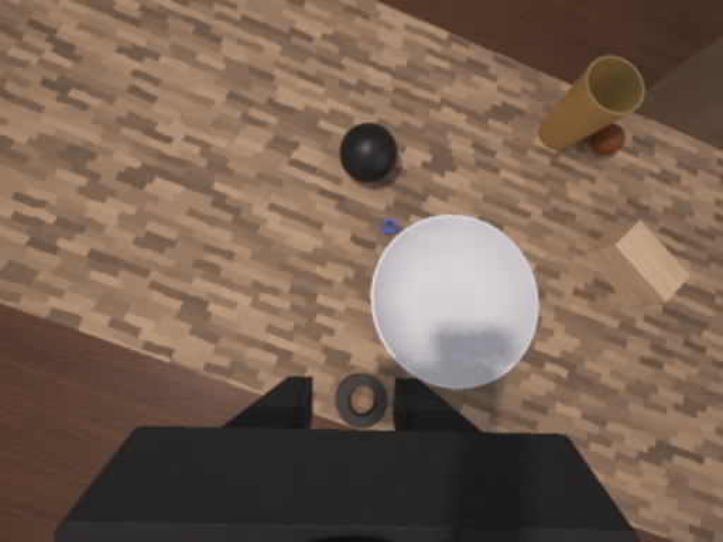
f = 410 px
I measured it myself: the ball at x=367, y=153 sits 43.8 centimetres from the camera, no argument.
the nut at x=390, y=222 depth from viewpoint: 48.9 centimetres
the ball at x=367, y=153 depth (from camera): 43.8 centimetres
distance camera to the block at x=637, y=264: 47 centimetres
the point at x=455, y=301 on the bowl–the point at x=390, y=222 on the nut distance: 12.2 centimetres
